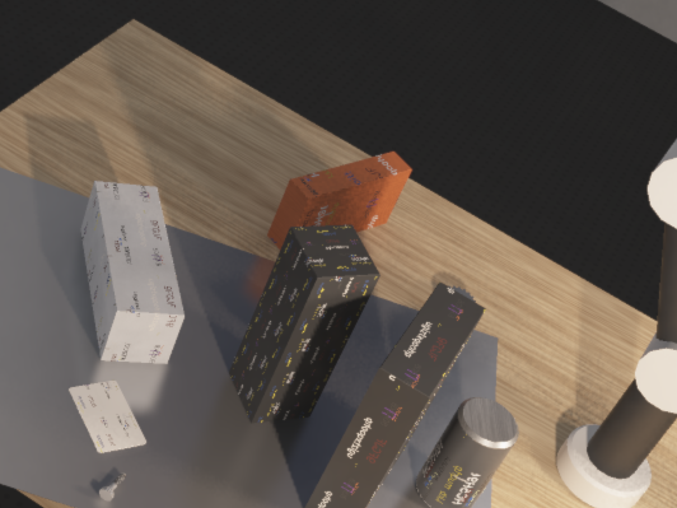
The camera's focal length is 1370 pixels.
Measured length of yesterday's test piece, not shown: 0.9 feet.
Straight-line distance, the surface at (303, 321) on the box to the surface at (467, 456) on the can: 0.7 feet.
